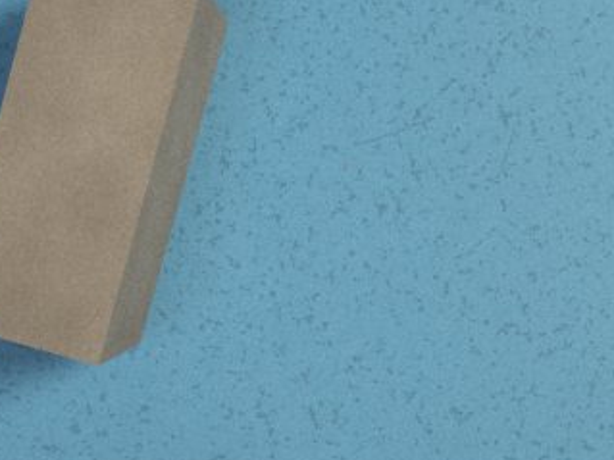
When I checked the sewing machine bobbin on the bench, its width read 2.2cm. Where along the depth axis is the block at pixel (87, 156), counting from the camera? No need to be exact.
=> ~25cm
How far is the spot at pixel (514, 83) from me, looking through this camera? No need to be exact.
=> ~29cm
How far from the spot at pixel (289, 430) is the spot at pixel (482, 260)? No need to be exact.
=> ~7cm
